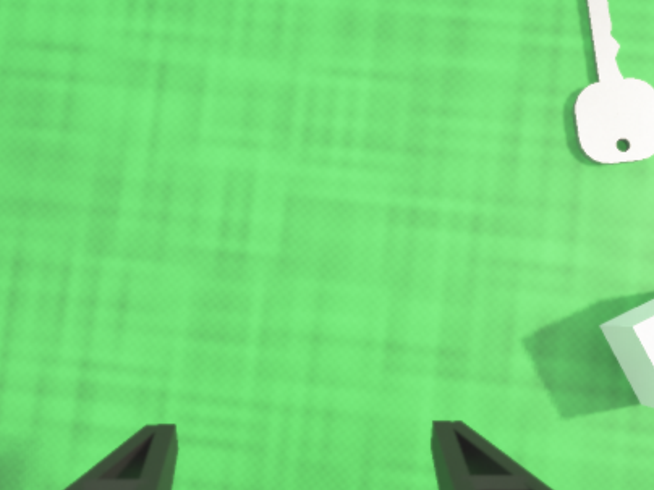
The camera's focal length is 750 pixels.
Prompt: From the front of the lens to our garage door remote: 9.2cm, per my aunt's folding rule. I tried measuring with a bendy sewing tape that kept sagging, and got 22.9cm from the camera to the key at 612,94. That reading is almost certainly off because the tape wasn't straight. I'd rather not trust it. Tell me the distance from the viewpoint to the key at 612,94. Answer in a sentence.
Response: The key at 612,94 has a depth from the camera of 21.2cm.

